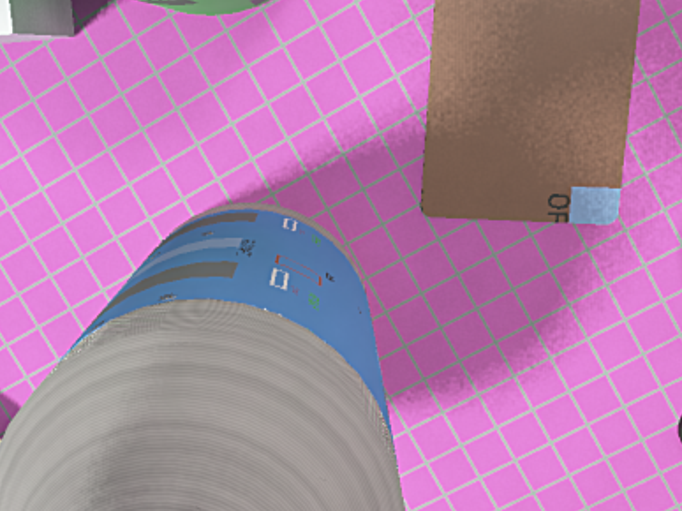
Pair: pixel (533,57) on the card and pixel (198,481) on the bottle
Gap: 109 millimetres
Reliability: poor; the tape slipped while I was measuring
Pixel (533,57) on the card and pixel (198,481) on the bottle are 202 millimetres apart.
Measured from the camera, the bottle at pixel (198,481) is 152 millimetres away.
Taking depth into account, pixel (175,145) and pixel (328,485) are 177 millimetres apart.
